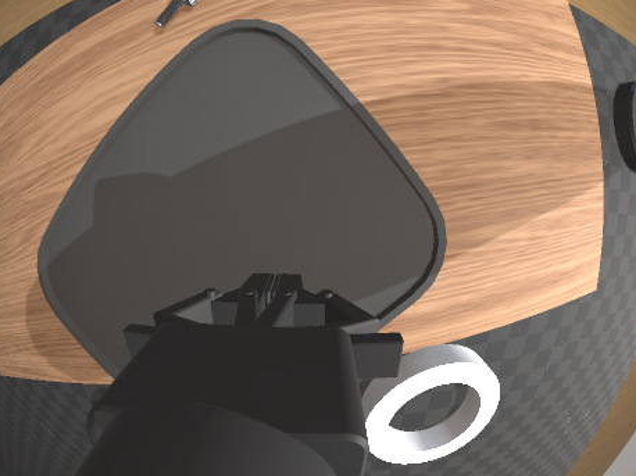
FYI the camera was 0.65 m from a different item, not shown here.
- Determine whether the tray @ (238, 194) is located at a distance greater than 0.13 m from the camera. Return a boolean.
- true
